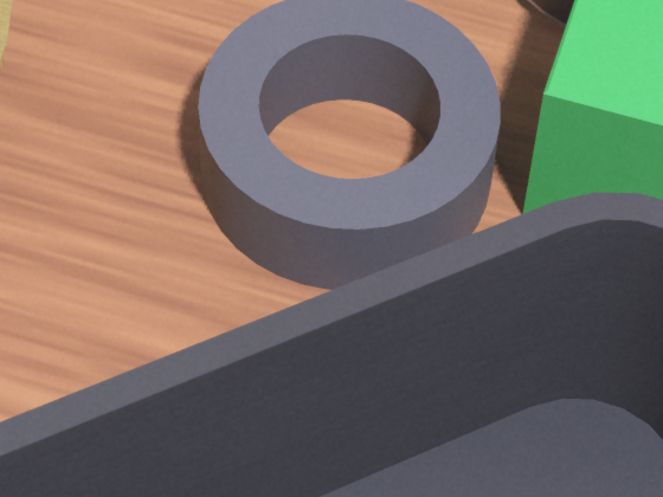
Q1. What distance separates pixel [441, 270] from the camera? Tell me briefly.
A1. That's 339 millimeters.

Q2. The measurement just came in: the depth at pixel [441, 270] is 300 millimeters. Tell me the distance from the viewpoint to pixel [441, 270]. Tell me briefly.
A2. That's 300 millimeters.

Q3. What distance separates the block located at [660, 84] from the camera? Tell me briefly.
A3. The camera is 341 millimeters from the block located at [660, 84].

